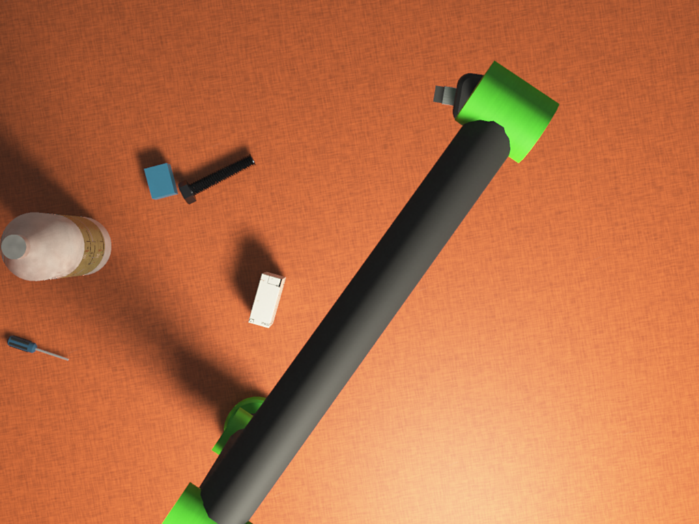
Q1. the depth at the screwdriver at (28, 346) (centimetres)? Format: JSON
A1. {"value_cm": 151.3}

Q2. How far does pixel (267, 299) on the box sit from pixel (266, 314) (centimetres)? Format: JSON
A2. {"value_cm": 2.1}

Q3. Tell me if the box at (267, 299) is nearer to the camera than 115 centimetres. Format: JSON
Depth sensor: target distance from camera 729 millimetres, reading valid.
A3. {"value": true}

